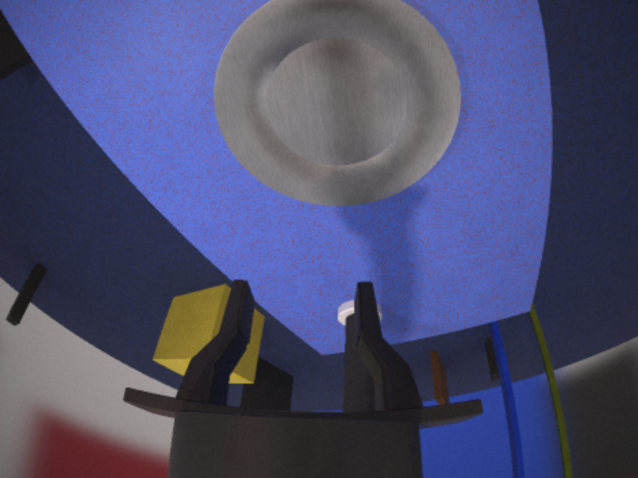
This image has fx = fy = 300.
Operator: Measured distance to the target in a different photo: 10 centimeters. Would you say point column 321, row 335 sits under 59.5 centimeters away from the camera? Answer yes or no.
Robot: no
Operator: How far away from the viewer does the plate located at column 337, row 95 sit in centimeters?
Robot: 28.9 centimeters
